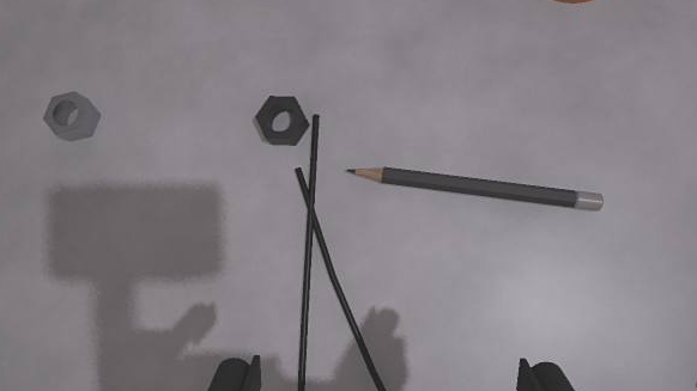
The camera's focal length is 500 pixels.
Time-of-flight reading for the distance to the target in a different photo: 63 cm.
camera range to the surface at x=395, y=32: 30.2 cm
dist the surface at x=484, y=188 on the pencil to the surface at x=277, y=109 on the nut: 12.7 cm
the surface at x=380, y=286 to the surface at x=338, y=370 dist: 5 cm
